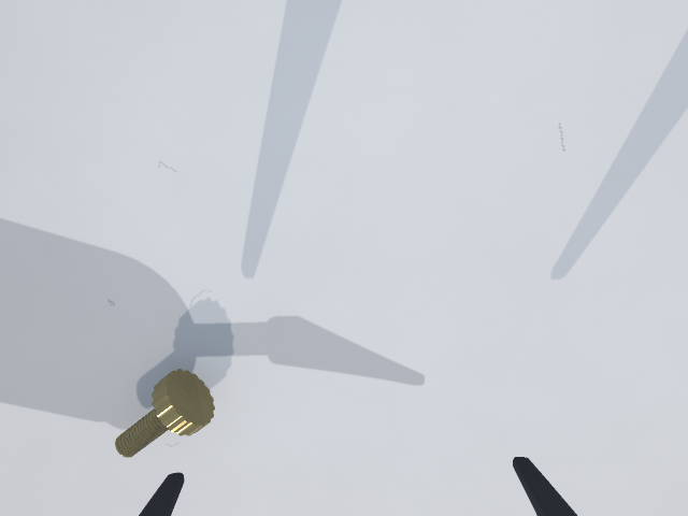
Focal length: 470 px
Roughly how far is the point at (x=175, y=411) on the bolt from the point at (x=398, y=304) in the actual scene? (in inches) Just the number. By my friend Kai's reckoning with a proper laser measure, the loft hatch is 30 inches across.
2.8
